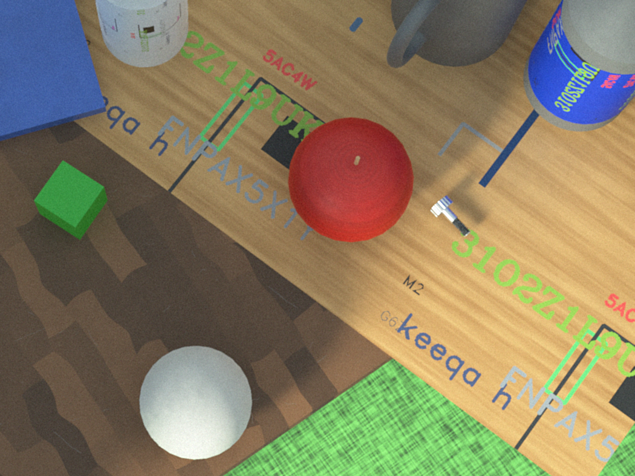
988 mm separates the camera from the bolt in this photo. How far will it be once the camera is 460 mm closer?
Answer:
528 mm
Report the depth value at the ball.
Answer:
Around 894 mm
